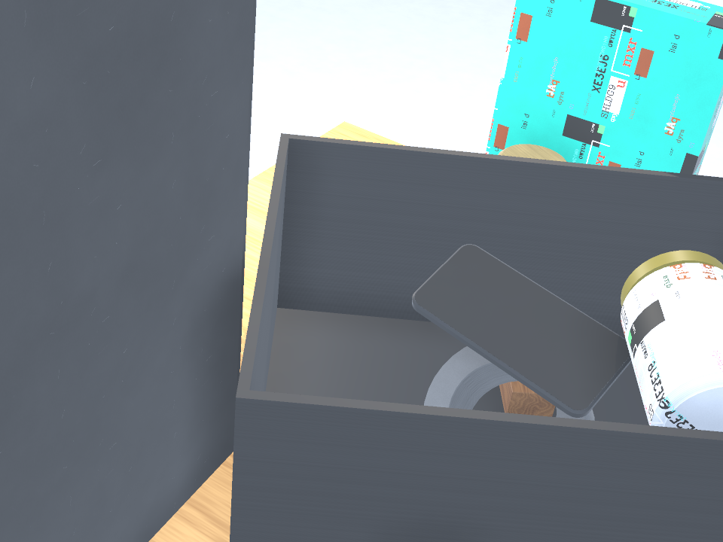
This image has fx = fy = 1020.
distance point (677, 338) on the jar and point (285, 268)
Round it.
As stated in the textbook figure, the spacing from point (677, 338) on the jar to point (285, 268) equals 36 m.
It looks closer to 36 centimetres, so I'd double-check that 36 m.
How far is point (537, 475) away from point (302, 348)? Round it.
About 31 centimetres, straight-line.
